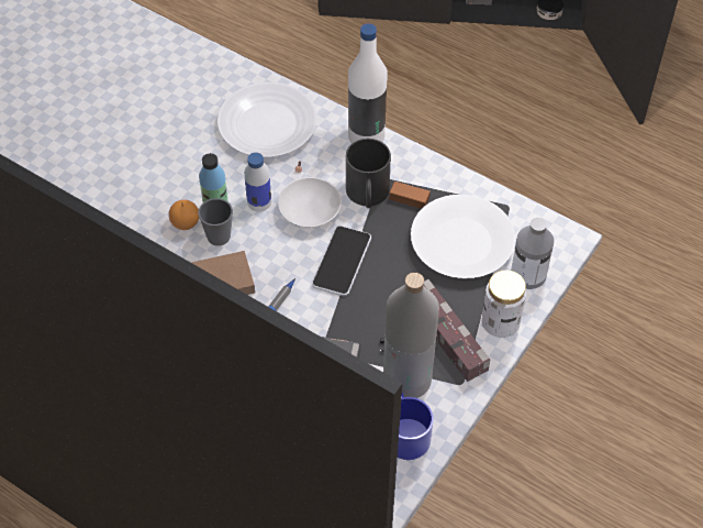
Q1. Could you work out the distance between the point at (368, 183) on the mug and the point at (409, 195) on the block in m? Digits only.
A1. 0.11

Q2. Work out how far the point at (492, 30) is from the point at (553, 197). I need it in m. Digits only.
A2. 0.7

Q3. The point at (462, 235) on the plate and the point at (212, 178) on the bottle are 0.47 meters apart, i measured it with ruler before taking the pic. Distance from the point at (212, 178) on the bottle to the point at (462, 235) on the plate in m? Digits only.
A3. 0.47

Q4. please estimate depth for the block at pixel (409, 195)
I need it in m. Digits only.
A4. 2.41

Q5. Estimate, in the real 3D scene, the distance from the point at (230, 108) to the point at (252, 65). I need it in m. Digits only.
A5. 0.14

